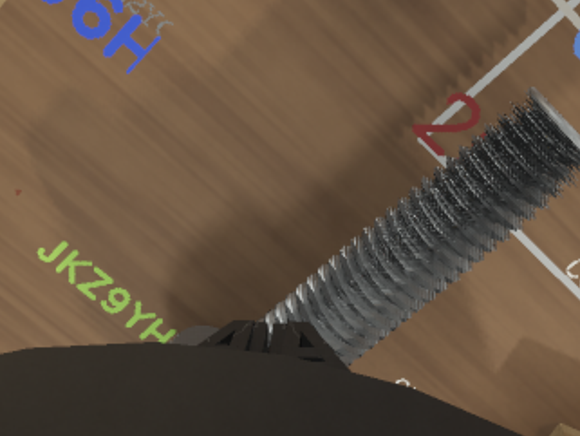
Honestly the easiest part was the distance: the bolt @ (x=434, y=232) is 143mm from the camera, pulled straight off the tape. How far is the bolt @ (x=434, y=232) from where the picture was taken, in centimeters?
14.3 cm.
